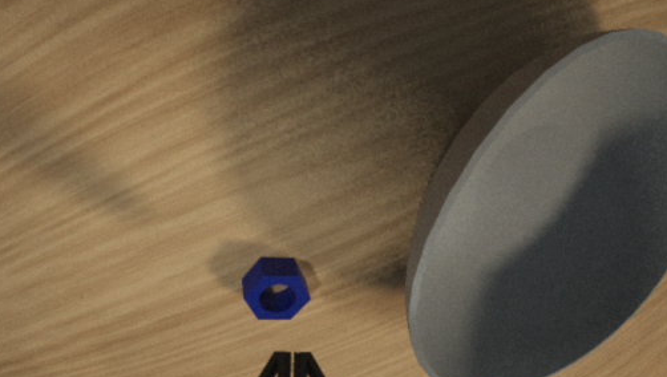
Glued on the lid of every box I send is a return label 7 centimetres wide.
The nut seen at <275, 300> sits 18 centimetres from the camera.
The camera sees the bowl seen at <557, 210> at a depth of 20 centimetres.
